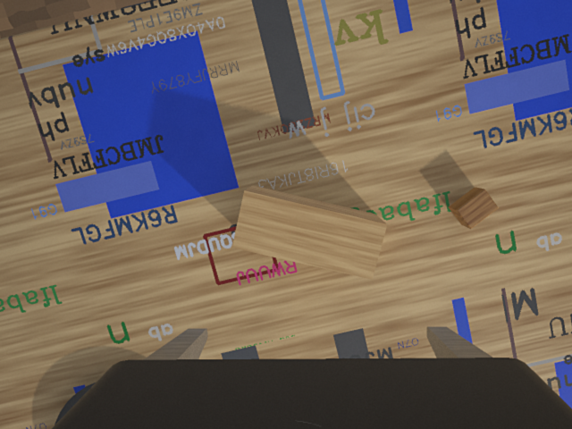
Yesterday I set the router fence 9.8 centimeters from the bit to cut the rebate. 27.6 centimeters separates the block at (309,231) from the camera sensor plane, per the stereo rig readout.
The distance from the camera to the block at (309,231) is 27.6 centimeters.
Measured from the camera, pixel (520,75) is 29.9 centimeters away.
